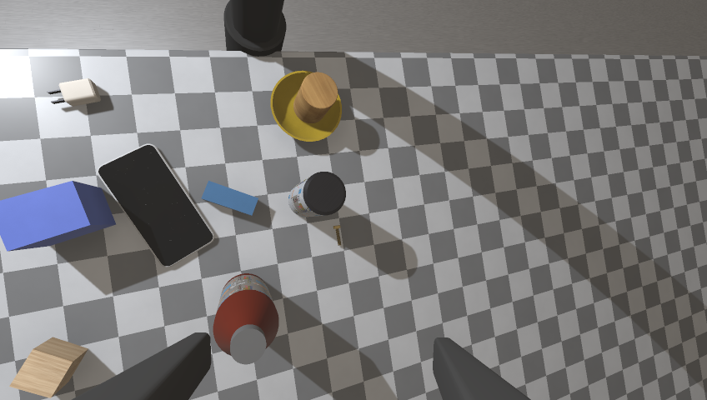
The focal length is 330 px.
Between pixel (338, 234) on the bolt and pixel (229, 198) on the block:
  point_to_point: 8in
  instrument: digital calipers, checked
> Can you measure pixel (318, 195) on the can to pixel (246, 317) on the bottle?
Approximately 7.1in.
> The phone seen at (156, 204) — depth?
Approximately 20.9in.
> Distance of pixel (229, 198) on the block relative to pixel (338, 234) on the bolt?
8in.
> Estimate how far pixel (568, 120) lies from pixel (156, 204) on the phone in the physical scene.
Approximately 37.3in.
